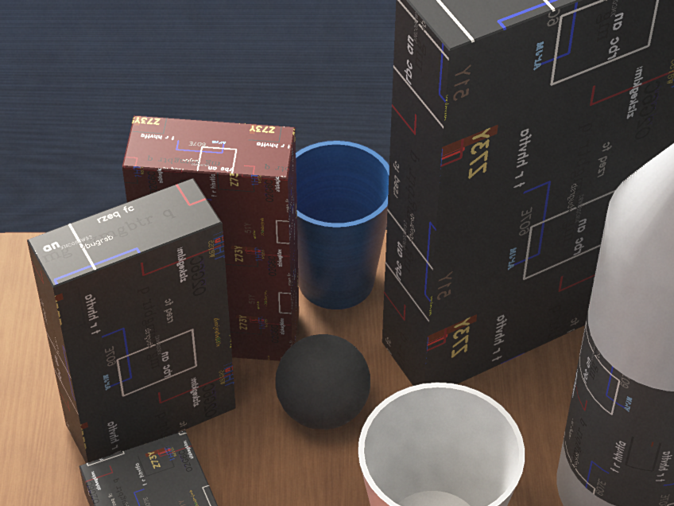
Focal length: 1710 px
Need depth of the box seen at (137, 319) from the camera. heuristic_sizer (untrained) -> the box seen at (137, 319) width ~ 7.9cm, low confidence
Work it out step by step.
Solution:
True size ~ 10.0 cm
Edge pixels: (47, 340), (227, 302)
Size in pixels = sqrt((227 - 47)**2 + (340 - 302)**2) = 184 px
Distance = focal length * true size / size in pixels = 1710 * 10.0 / 184 = 92.9 cm
